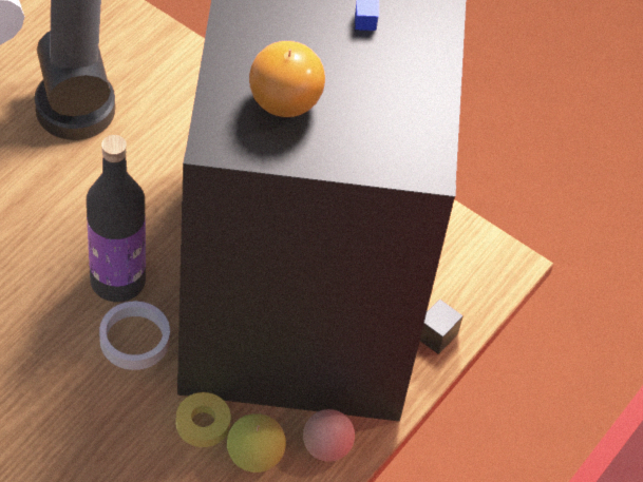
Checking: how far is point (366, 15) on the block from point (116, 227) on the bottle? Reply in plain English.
Looks like 1.5 ft.

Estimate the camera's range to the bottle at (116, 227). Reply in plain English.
It's about 7.2 ft away.

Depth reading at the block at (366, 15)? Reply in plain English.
Roughly 6.4 ft from the viewpoint.

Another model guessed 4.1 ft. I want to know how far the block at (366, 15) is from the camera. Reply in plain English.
Roughly 6.4 ft from the viewpoint.

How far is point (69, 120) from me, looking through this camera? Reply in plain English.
That's 8.1 ft.

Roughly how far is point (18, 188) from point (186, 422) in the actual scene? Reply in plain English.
My estimate is 1.5 ft.

